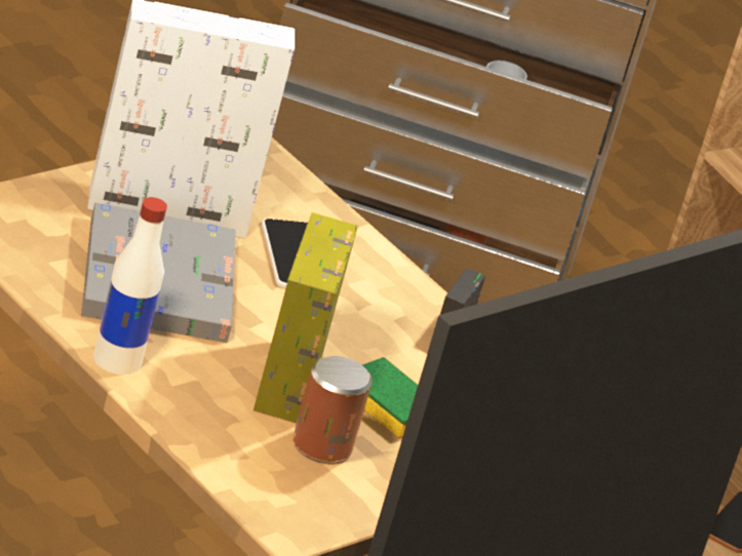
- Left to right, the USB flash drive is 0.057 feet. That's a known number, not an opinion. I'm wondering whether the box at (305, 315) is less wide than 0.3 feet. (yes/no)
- Yes.
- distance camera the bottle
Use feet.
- I'd say 14.6 feet.
